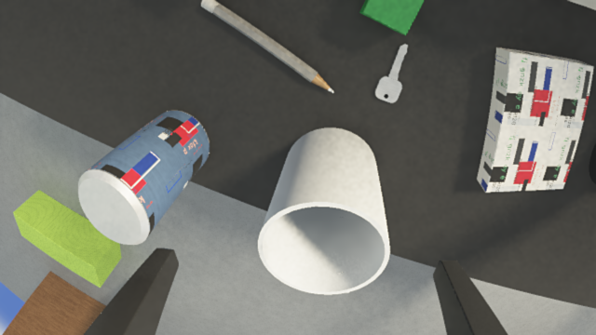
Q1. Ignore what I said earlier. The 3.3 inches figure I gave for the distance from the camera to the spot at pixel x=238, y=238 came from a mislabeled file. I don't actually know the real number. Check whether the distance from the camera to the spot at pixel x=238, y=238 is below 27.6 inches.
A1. Nope.

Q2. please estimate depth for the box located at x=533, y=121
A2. The range from the camera to the box located at x=533, y=121 is 7.9 inches.

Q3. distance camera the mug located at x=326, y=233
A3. The mug located at x=326, y=233 is at a depth of 10.3 inches.

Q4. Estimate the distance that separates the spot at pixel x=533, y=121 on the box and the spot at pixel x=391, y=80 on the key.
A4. Going straight from the spot at pixel x=533, y=121 on the box to the spot at pixel x=391, y=80 on the key covers 5.2 inches.

